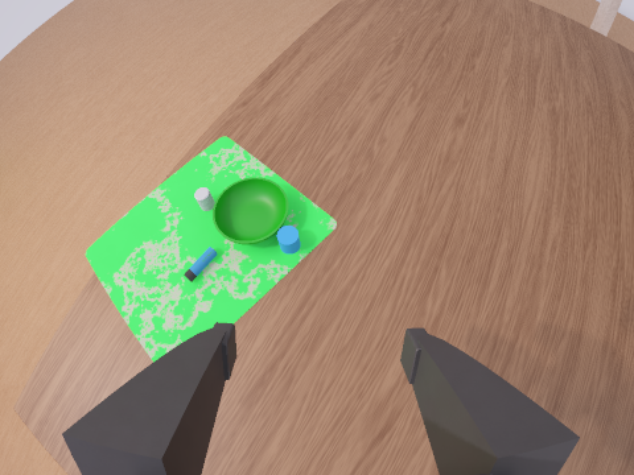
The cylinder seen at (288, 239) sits 16.9 inches from the camera.
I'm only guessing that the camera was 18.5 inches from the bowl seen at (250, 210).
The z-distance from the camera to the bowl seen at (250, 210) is 18.8 inches.
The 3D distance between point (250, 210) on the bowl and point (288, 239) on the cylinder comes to 3.3 inches.
